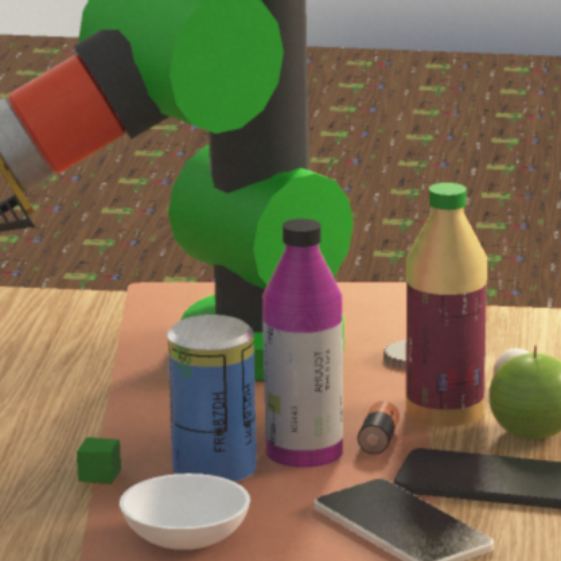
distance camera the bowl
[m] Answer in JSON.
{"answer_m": 2}
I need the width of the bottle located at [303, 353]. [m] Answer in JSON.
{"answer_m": 0.06}
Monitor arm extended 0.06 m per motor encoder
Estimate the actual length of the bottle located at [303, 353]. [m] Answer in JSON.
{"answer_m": 0.2}
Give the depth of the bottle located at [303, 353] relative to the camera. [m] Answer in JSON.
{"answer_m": 2.05}
